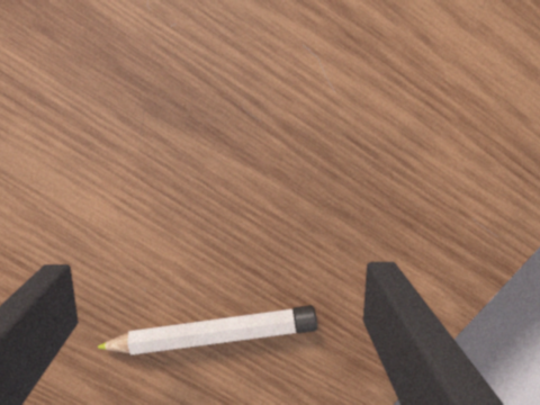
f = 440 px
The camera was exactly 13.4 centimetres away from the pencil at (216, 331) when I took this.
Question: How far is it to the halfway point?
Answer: 6.7 centimetres

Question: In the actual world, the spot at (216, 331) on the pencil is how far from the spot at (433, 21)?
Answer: about 10.7 centimetres

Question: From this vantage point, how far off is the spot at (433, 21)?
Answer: about 11.9 centimetres

